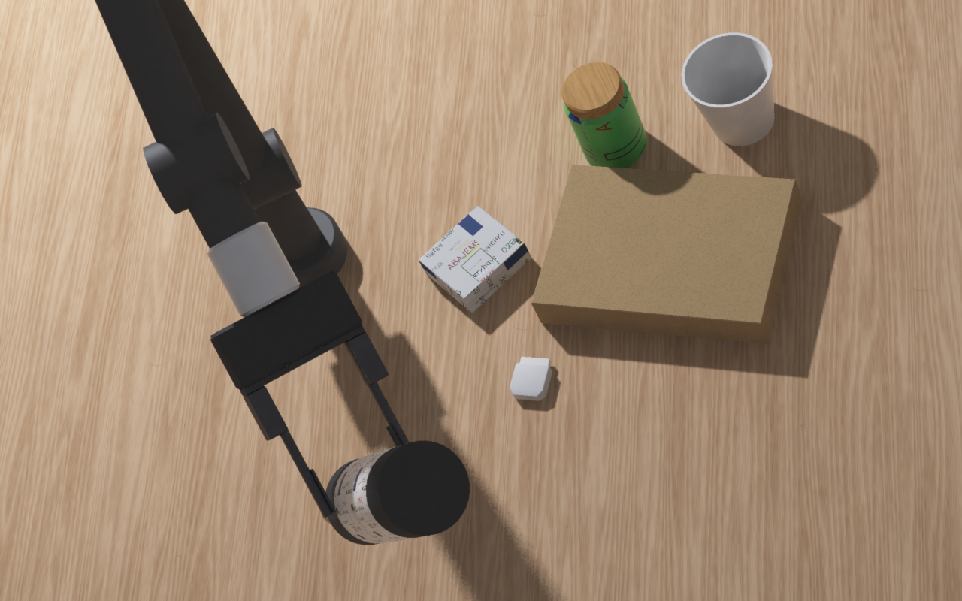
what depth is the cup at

Approximately 2.4 metres.

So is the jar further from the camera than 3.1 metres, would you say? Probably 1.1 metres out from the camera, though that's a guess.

no

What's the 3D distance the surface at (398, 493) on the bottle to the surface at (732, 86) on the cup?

Straight line: 0.7 metres.

